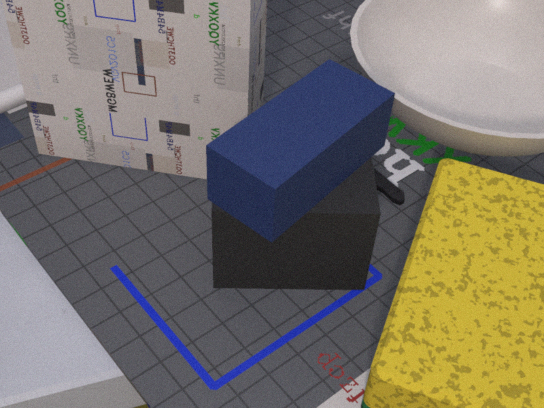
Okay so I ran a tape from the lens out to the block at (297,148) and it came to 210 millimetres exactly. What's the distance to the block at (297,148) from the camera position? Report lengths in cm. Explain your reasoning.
Distance from the camera = 21.0 cm (as stated)
So the depth is 21.0 cm.
